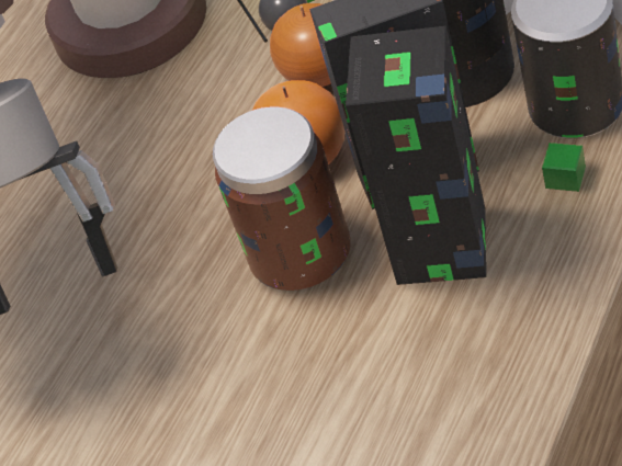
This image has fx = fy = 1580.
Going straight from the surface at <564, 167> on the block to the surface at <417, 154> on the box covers 0.16 metres.
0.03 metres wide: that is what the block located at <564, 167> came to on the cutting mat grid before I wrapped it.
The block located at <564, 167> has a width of 0.03 metres.
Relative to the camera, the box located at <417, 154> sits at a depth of 1.06 metres.
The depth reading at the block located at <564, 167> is 1.17 metres.
